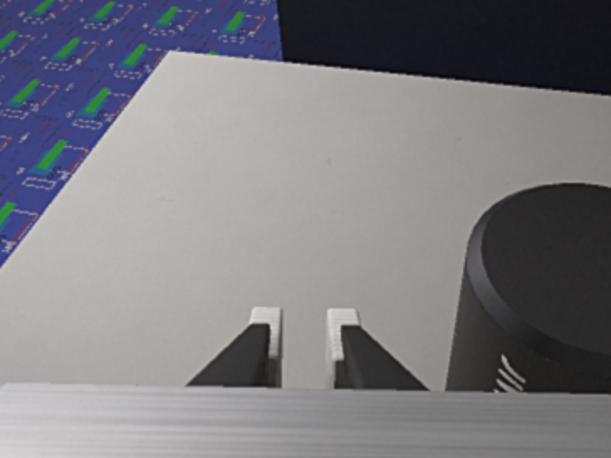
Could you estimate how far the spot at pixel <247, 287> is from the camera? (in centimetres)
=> About 34 cm.
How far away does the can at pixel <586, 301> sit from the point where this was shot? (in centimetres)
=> The camera is 18.9 cm from the can at pixel <586, 301>.
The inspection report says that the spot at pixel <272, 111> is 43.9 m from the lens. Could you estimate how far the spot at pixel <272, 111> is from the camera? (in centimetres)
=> About 43.9 cm, going by the photo. Is 43.9 m a typo?
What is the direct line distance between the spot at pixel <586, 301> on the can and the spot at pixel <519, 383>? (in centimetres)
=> Looks like 3.1 cm.
